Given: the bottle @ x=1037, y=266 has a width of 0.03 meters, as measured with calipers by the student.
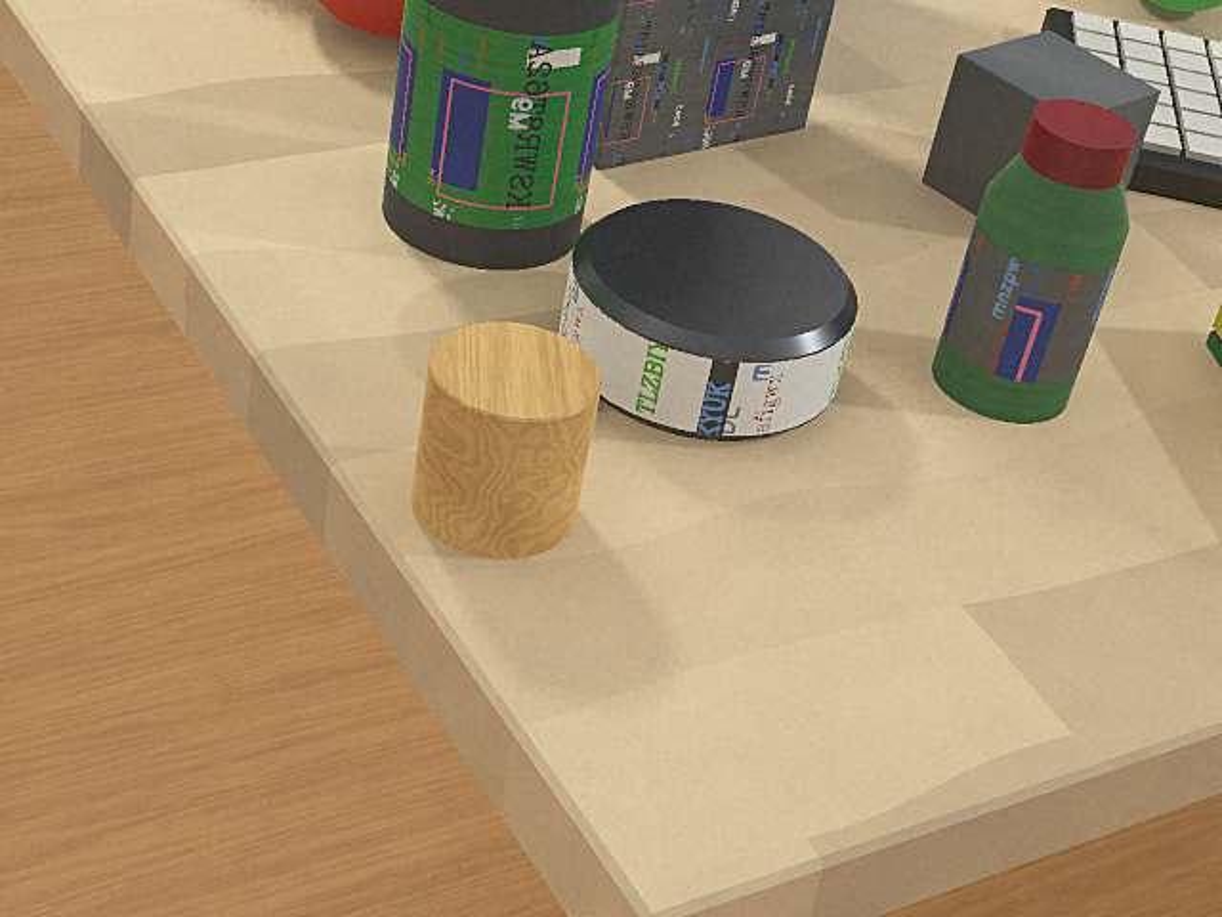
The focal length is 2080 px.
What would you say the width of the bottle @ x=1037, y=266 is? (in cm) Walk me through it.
Real span = 3.0 cm (your figure)
No estimate is needed, so the answer is 3.0 cm.
